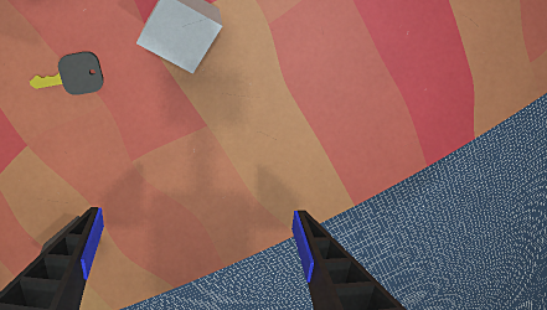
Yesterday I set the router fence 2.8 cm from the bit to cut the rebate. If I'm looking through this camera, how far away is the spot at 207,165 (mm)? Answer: 303
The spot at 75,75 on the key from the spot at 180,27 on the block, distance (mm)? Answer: 87
